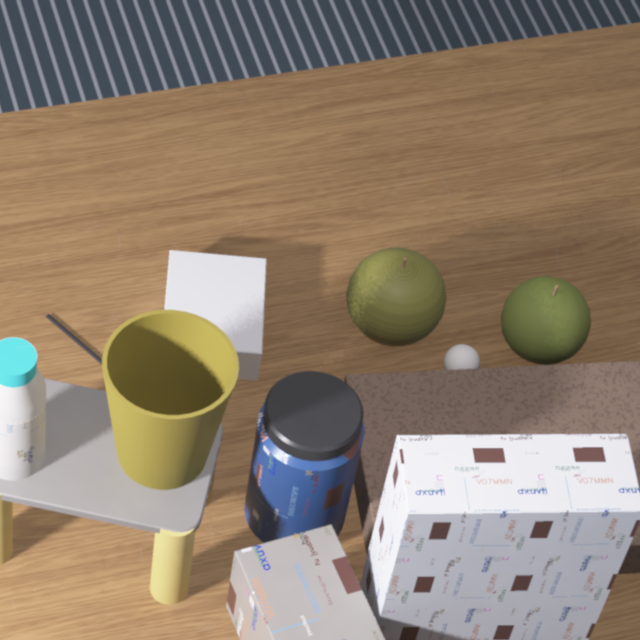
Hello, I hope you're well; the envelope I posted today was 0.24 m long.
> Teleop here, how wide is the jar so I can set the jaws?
0.07 m.
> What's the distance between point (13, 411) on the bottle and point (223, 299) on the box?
0.28 m.
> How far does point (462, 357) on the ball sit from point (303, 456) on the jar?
0.23 m.
